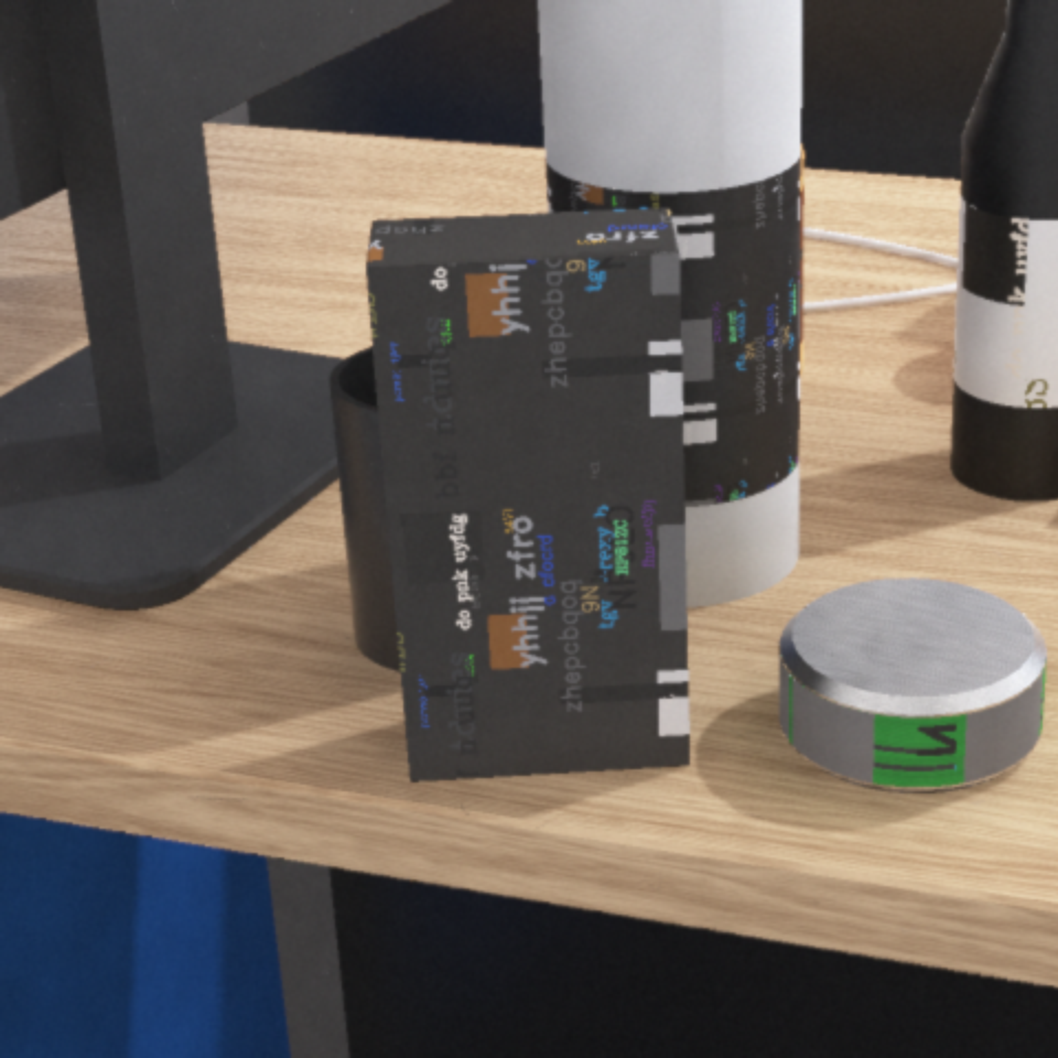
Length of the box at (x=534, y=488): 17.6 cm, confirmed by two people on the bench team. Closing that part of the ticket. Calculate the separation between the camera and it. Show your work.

True size ≈ 17.6 cm (your figure)
Endpoints: (520, 213), (544, 773)
Size in the image = √((544 − 520)² + (773 − 213)²) = 561 px
Focal length ≈ 2290 px
Distance from the camera = focal length × true size / size in the image = 2290 × 17.6 / 561 = 71.8 cm
